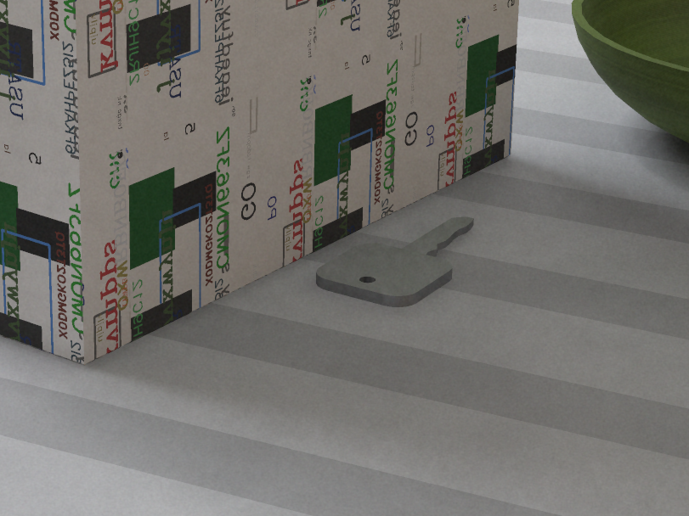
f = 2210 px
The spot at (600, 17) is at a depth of 66.9 centimetres.
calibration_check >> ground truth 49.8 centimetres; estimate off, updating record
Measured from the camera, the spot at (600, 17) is 49.8 centimetres away.
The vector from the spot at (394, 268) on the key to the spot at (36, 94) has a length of 8.2 centimetres.
